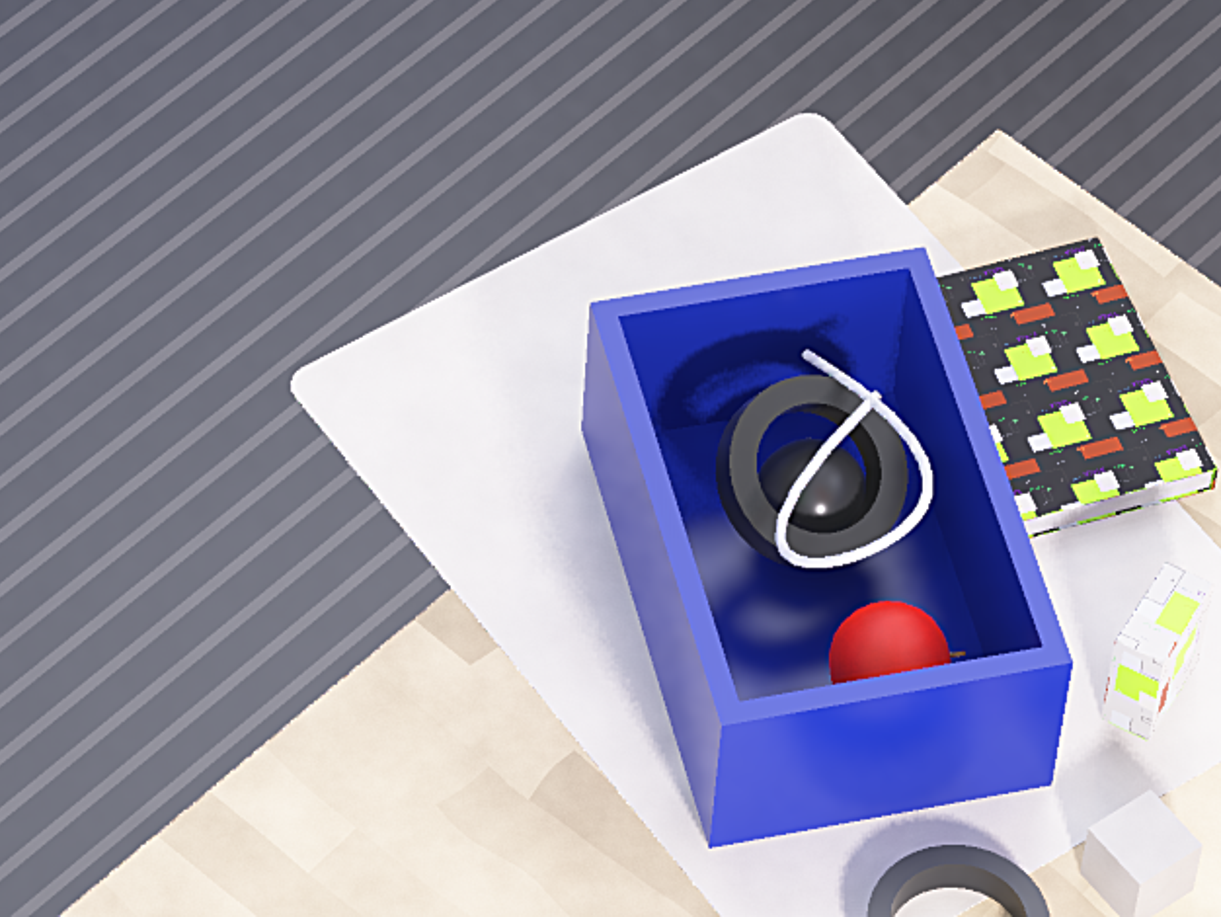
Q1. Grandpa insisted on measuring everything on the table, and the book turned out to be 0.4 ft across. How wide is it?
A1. 0.4 ft.

